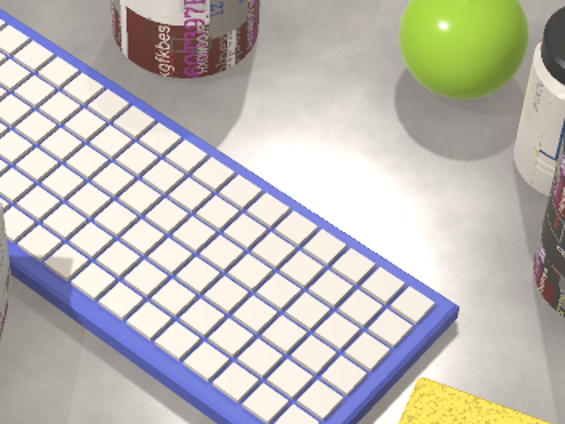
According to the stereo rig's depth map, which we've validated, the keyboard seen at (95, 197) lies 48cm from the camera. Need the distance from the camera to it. 48cm
